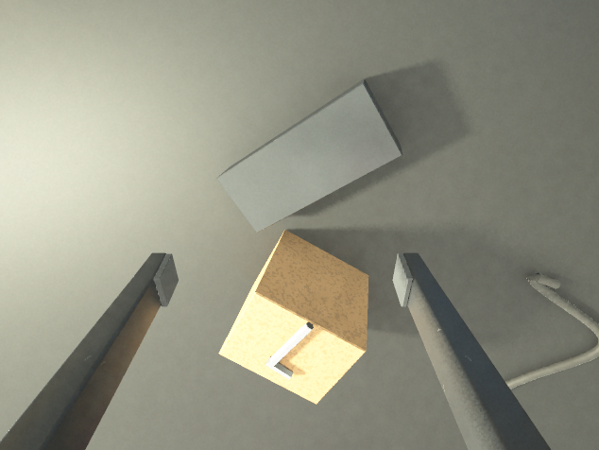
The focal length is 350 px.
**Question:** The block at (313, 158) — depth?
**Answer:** Its depth is about 230mm.

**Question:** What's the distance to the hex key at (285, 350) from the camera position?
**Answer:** It's about 228mm away.

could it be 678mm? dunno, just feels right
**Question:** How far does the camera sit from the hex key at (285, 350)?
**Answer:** It's about 228mm away.

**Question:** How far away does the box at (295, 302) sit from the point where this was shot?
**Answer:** That's 227mm.

